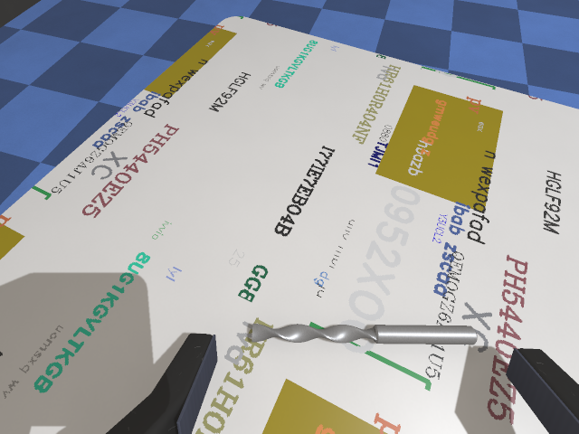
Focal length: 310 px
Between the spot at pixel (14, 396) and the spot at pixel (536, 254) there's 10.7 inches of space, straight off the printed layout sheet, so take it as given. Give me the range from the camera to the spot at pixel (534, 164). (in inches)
Roughly 8.3 inches
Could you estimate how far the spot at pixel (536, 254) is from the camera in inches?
Roughly 6.9 inches
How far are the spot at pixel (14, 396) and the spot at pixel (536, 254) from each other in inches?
10.7 inches
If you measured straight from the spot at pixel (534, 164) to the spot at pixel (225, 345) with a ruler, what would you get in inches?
Roughly 9 inches
